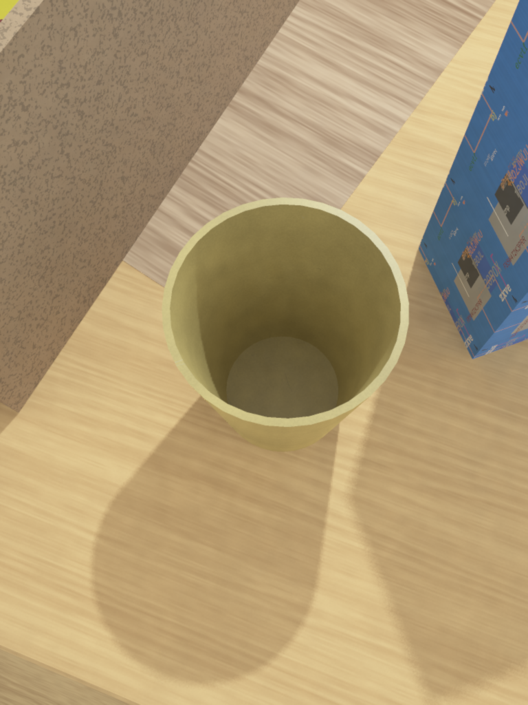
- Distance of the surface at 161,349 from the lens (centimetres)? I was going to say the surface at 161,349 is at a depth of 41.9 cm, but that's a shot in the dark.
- It's roughly 37.9 cm from the lens.
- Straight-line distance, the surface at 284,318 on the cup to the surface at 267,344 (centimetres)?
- It comes to 2.3 cm.
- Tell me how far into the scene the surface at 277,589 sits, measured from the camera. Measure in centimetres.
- About 33.9 cm.
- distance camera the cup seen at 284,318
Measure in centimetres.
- It's about 35.8 cm away.
